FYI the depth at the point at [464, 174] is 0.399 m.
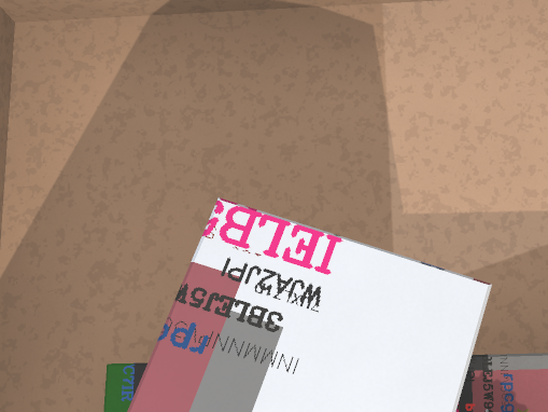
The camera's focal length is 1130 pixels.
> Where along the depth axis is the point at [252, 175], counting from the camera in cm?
41 cm.
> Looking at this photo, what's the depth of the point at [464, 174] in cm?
39.9 cm.
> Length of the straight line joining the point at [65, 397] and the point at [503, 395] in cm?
15.8 cm.
